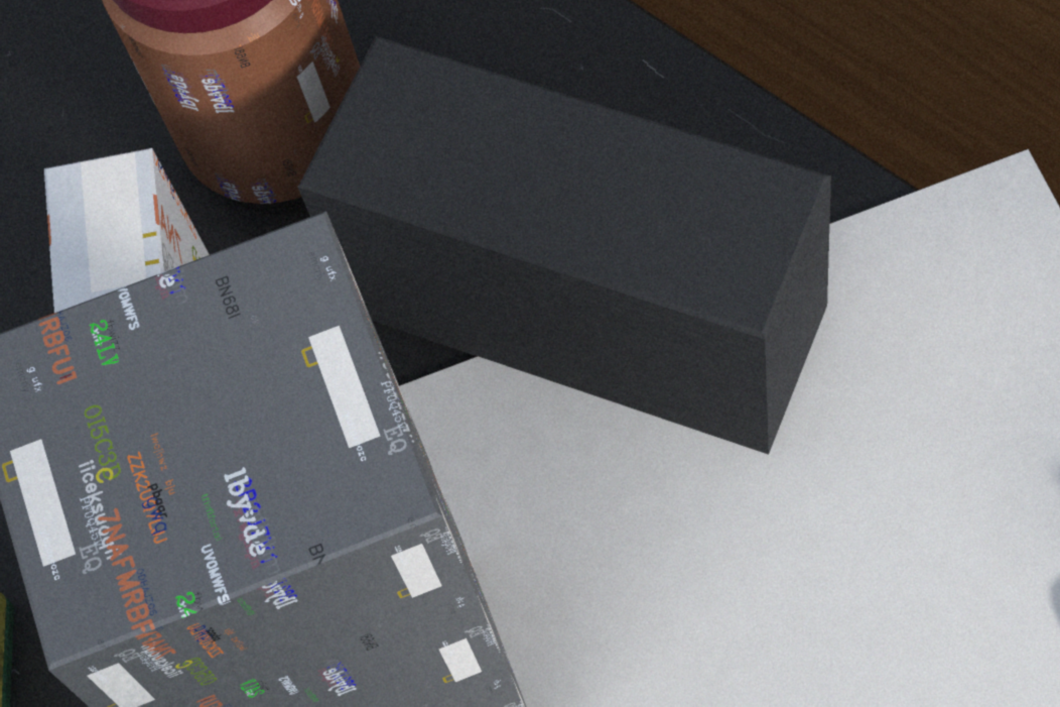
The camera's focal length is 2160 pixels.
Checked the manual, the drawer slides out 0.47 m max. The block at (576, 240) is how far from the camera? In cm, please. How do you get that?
Physical size ≈ 15.2 cm
Edge pixels: (315, 153), (820, 322)
Size in the image = √((820 - 315)² + (322 - 153)²) = 533 px
Distance from the camera = focal length × physical size / size in the image = 2160 × 15.2 / 533 = 61.6 cm
